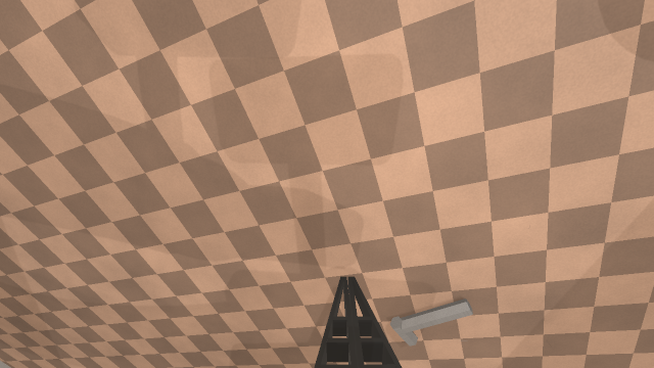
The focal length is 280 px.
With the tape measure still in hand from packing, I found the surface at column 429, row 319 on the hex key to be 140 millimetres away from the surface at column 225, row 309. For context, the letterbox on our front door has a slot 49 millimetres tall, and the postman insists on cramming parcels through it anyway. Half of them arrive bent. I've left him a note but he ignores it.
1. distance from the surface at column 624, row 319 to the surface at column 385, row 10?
203 millimetres.
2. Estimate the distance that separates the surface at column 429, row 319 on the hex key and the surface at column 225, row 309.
140 millimetres.
